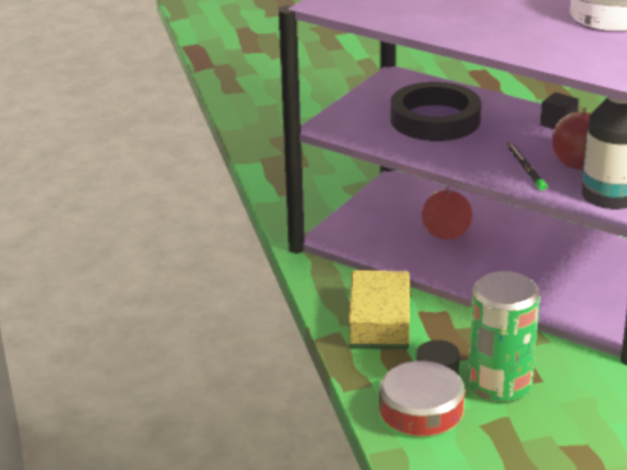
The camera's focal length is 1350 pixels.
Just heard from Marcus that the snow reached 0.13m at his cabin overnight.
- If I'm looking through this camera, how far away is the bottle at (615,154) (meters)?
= 1.34
